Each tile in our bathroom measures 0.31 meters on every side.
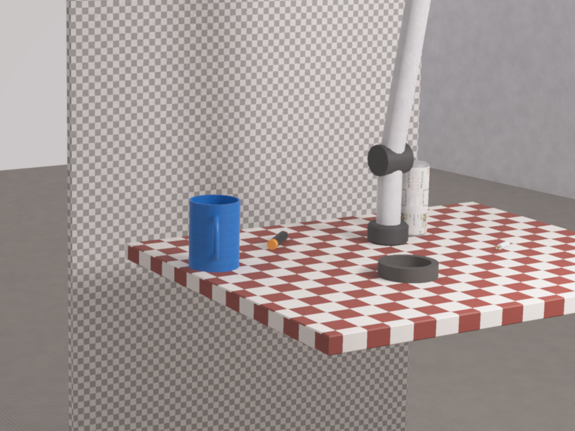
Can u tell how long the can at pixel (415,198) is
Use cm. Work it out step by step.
Distance from the camera ≈ 287.2 cm
Endpoints: (413, 236), (416, 160)
Span in pixels = √((416 − 413)² + (236 − 160)²) = 76 px
Focal length ≈ 1580 px
Real span = distance from the camera × span in pixels ÷ focal length = 287.2 × 76 ÷ 1580 = 13.8 cm
